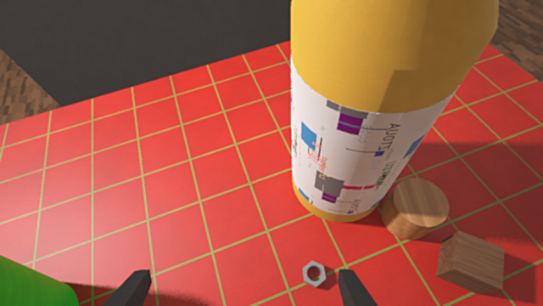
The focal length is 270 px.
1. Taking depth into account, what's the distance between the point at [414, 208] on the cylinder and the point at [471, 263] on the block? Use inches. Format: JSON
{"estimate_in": 1.5}
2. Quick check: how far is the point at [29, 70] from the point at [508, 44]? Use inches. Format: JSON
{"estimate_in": 86.7}
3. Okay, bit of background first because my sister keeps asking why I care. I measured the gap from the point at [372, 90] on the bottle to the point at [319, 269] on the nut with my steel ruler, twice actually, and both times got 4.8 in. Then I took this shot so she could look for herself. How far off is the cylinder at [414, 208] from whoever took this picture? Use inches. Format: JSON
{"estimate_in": 6.3}
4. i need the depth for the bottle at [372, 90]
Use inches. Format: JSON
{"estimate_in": 3.3}
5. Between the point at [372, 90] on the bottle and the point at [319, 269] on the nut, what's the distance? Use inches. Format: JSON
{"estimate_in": 4.8}
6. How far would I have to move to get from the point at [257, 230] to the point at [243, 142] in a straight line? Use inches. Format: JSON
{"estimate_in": 3}
